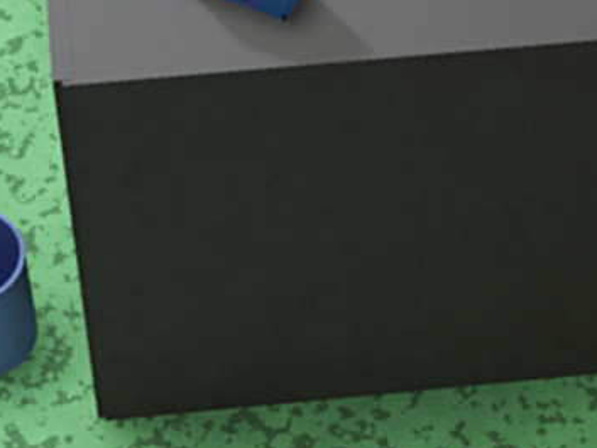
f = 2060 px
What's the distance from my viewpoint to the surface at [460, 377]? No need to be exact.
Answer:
1.5 m
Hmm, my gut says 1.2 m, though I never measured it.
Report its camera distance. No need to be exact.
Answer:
1.5 m
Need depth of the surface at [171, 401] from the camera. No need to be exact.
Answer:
1.5 m
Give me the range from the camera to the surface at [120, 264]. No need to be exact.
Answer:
1.3 m
